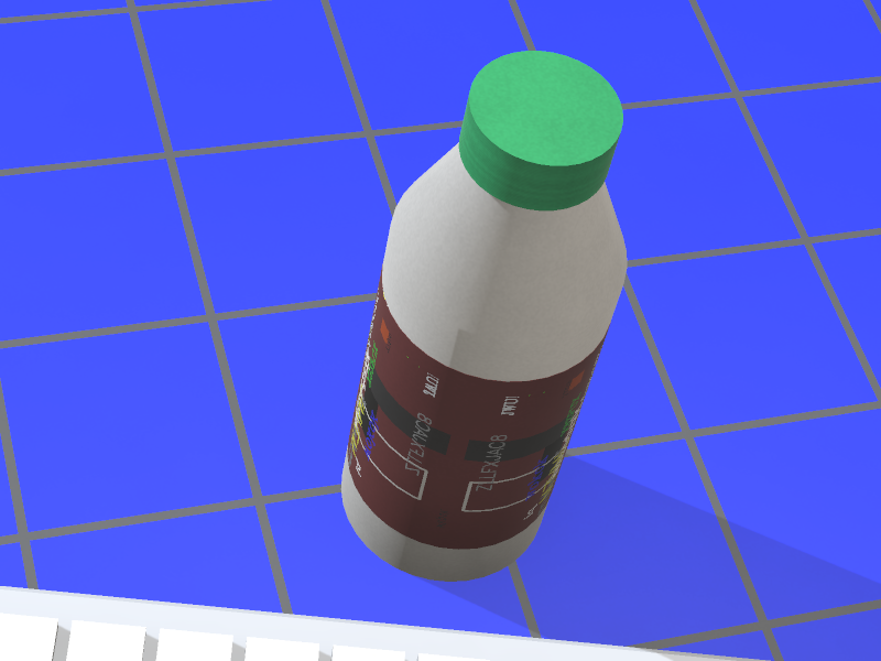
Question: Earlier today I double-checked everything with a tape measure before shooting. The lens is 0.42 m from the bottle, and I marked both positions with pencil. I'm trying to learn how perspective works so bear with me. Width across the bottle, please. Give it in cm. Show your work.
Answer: Distance from the camera = 42.0 cm (given)
Edge pixels: (380, 279), (599, 352)
Size in pixels = √((599 − 380)² + (352 − 279)²) = 231 px
Focal length ≈ 2050 px
Physical size = distance from the camera × size in pixels / focal length = 42.0 × 231 / 2050 = 4.7 cm
